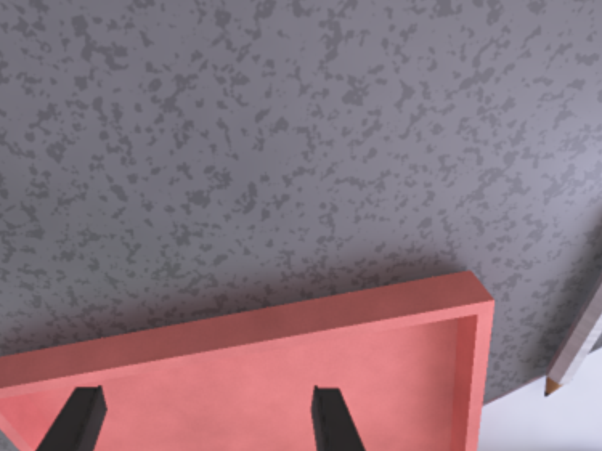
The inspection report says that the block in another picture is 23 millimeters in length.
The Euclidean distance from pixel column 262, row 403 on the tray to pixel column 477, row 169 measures 136 millimeters.
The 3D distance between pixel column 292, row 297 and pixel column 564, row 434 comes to 180 millimeters.
